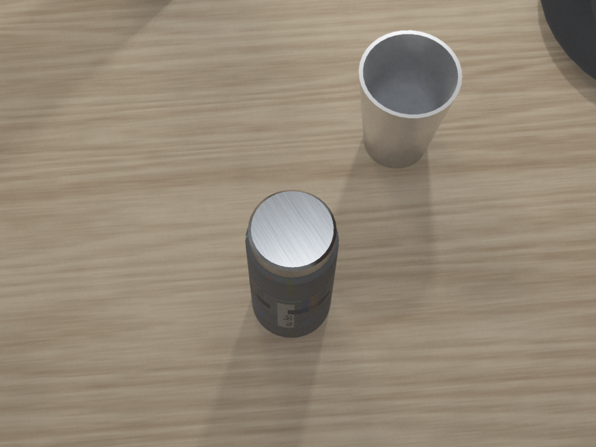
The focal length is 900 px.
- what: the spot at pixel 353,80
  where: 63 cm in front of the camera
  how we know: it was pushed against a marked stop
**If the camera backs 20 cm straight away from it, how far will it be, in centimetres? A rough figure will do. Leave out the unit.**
83

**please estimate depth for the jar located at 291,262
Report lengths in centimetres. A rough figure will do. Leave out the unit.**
45

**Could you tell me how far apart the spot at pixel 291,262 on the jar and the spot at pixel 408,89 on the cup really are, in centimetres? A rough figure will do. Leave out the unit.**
19

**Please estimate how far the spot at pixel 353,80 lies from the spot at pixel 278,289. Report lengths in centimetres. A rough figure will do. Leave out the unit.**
21

